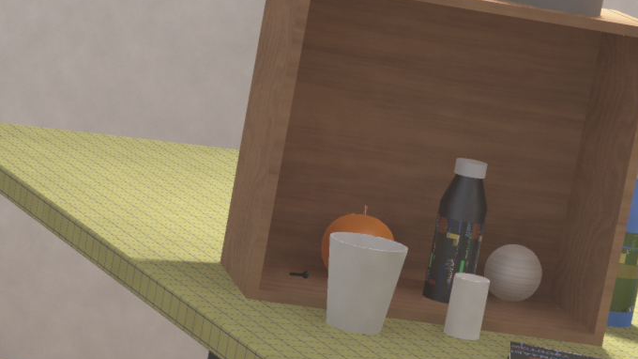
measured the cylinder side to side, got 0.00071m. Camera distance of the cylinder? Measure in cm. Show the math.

0.00071m can't be right, so I'll go by the picture.
Real span ≈ 3.2 cm
Edge pixels: (449, 303), (484, 310)
Apparent span = √((484 - 449)² + (310 - 303)²) = 36 px
Focal length ≈ 2540 px
Depth = focal length × real span / apparent span = 2540 × 3.2 / 36 = 225.8 cm
